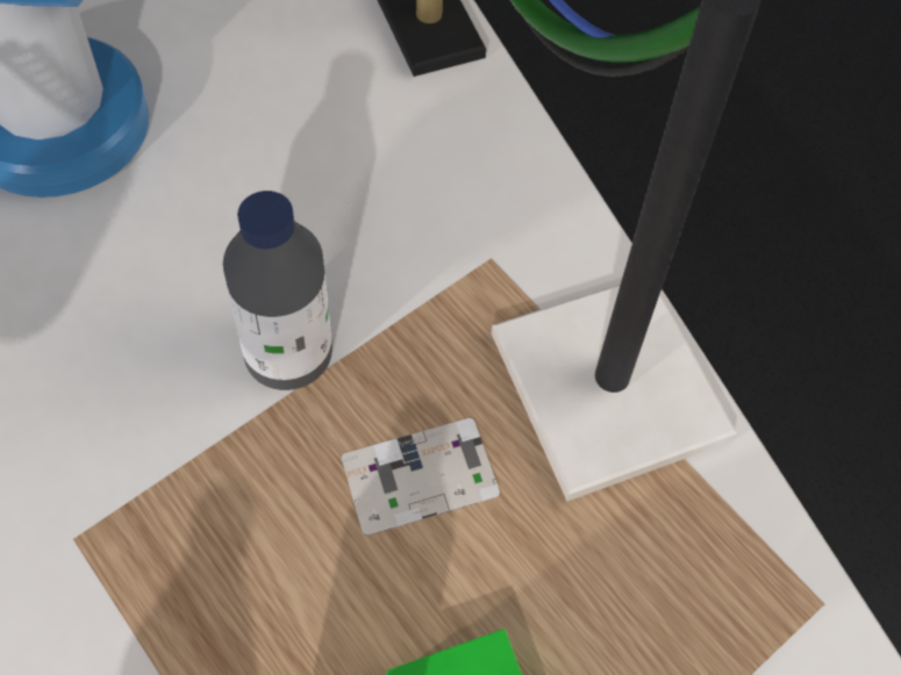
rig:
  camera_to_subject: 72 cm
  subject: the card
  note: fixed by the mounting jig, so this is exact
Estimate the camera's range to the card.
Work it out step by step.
Depth ≈ 72.0 cm (as stated)
There's nothing to calculate: the depth is 72.0 cm.
